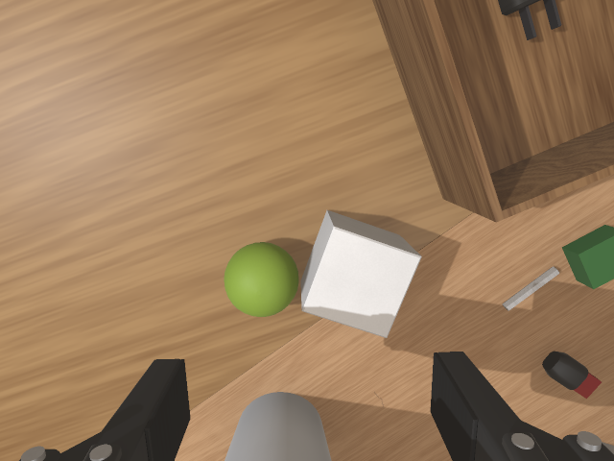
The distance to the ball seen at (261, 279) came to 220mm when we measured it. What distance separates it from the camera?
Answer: 220mm.
